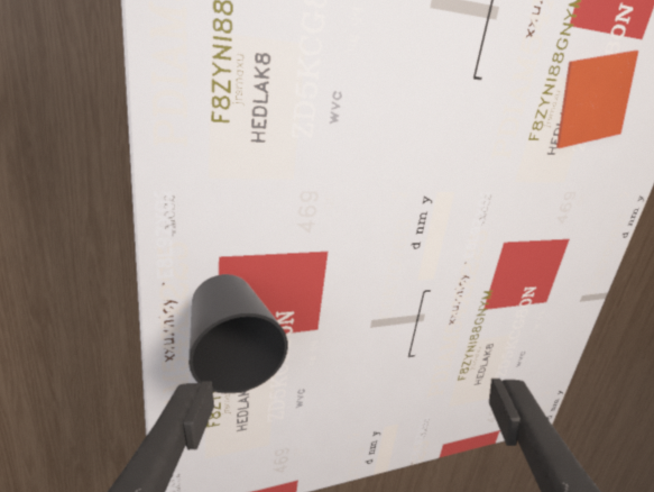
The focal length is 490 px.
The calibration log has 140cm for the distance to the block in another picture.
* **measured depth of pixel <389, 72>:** 43.4cm.
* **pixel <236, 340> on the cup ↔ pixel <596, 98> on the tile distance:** 45.2cm.
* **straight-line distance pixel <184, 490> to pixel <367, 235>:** 36.1cm.
